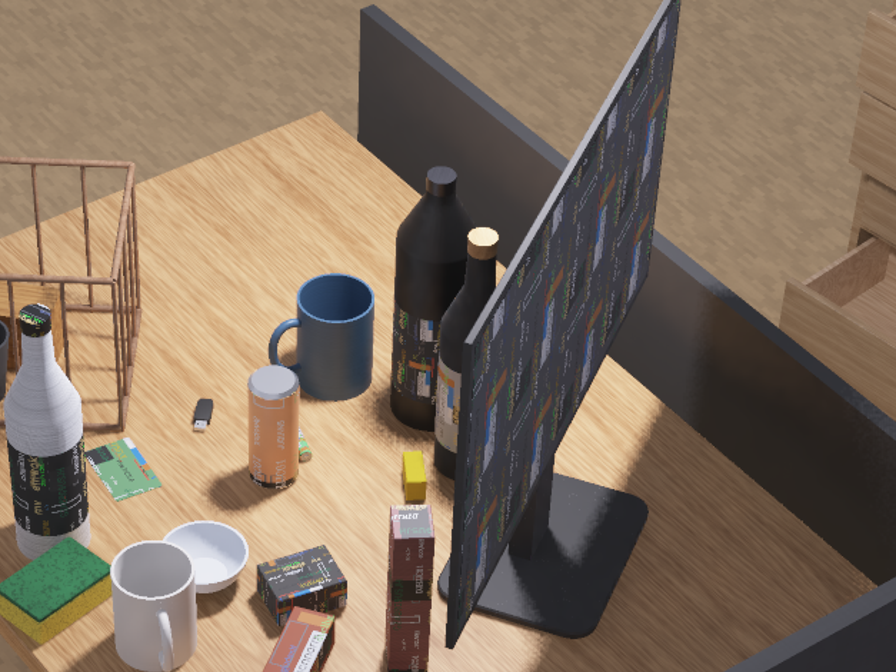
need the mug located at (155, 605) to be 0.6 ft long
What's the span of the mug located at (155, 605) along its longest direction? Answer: Roughly 0.4 ft
